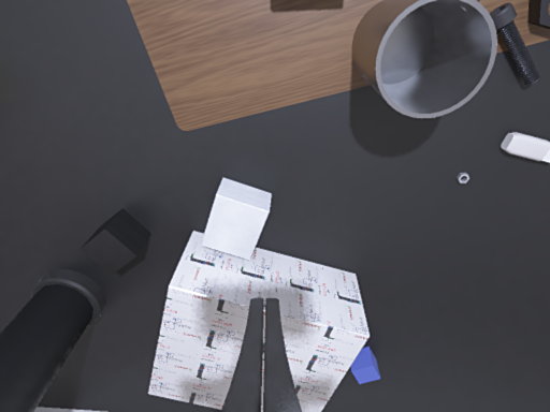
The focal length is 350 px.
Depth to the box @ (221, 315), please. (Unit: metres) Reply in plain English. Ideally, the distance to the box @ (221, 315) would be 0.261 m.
Measured from the camera, the box @ (221, 315) is 0.352 m away.
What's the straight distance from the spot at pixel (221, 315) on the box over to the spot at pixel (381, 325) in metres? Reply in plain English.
The Euclidean distance from the spot at pixel (221, 315) on the box to the spot at pixel (381, 325) measures 0.244 m.
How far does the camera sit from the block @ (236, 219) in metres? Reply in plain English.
The block @ (236, 219) sits 0.361 m from the camera.
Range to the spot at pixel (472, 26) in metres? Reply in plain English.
The depth at the spot at pixel (472, 26) is 0.229 m.
